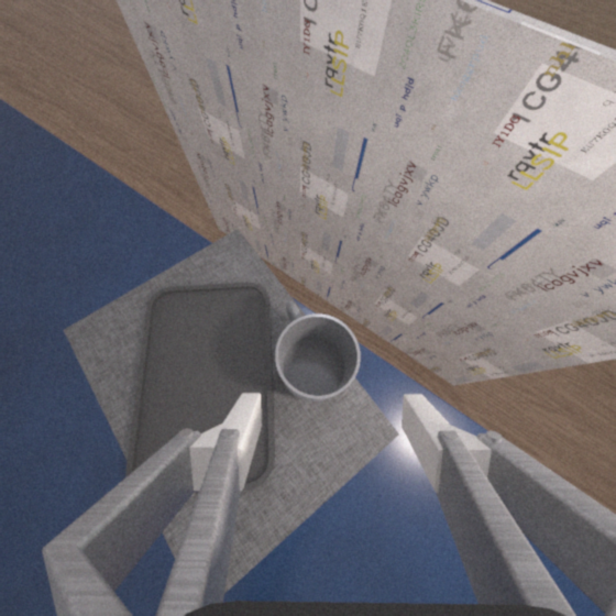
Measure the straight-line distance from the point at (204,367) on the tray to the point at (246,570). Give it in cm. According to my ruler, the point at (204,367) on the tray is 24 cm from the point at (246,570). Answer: 24 cm
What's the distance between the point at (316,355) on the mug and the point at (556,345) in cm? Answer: around 65.4 cm
